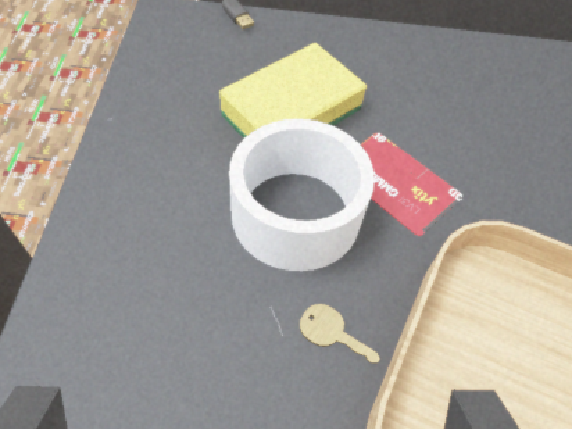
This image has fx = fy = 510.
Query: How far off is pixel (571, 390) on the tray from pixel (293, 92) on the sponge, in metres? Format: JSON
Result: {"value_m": 0.279}
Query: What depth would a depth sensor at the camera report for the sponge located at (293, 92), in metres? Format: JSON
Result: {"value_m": 0.407}
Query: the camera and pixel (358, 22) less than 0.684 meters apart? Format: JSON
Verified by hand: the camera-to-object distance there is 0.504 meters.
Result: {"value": true}
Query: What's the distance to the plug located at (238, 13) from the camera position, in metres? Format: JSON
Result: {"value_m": 0.484}
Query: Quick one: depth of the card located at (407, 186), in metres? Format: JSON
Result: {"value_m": 0.394}
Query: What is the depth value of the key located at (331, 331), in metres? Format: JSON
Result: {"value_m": 0.321}
